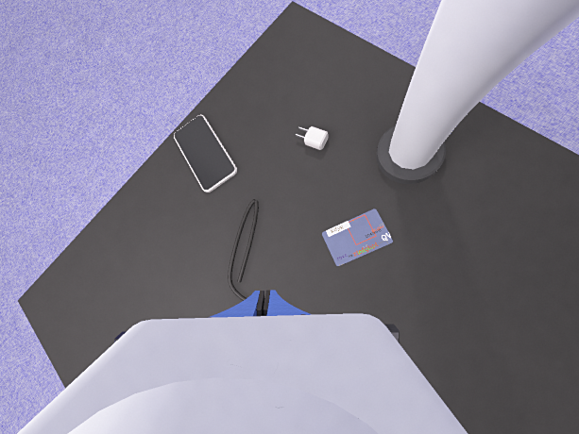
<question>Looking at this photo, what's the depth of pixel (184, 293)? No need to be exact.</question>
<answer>~17 in</answer>
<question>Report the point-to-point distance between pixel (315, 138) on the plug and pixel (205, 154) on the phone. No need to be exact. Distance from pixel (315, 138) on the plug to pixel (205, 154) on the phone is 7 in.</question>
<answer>7 in</answer>
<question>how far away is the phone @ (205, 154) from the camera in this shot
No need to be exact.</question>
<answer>~17 in</answer>
